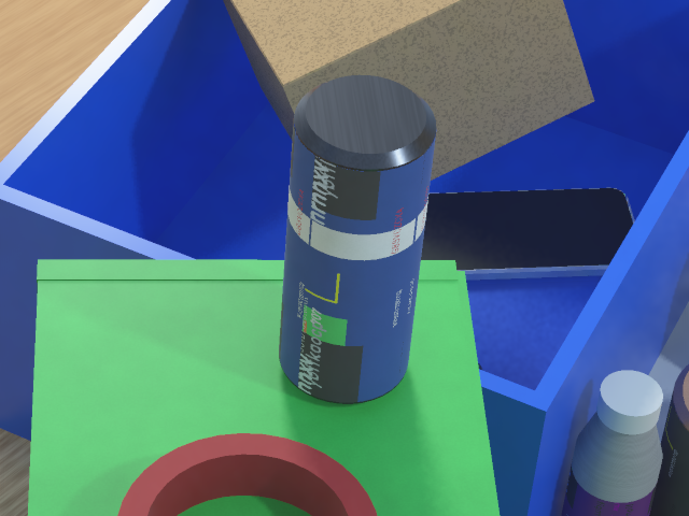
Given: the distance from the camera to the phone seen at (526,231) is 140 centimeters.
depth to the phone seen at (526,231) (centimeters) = 140
